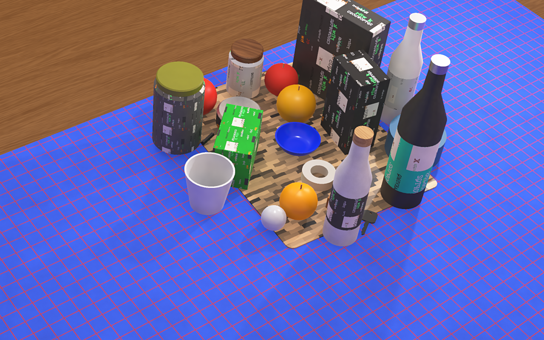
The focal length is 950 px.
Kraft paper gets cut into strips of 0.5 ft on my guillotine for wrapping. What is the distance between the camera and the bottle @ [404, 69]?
about 5.7 ft
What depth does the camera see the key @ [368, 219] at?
about 5.4 ft
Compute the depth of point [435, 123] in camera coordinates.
about 5 ft
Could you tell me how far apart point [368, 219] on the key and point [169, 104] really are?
about 1.3 ft
